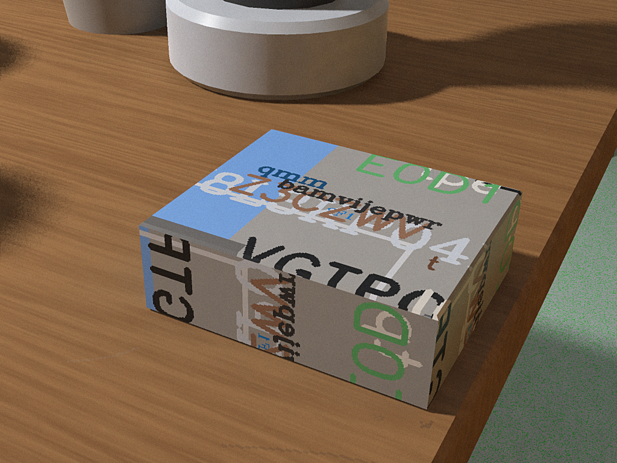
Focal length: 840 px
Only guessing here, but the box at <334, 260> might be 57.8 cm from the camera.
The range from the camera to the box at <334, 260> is 21.1 cm.
